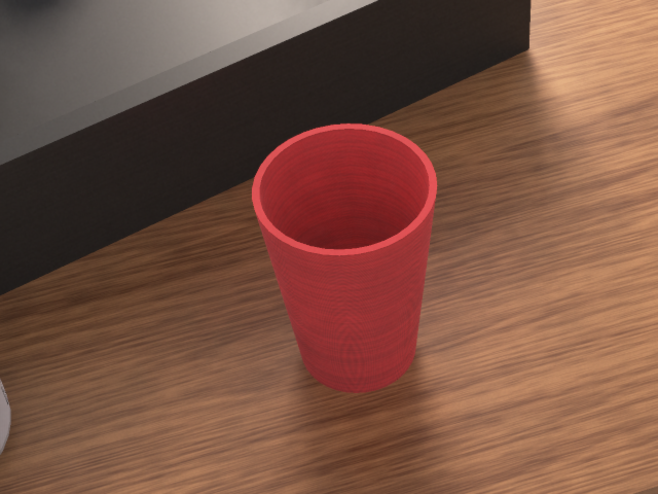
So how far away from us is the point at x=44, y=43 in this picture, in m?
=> 0.804
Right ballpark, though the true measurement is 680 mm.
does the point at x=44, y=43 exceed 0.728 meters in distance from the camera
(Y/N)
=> N
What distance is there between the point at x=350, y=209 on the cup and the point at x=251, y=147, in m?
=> 0.088
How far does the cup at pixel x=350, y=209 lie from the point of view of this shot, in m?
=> 0.527
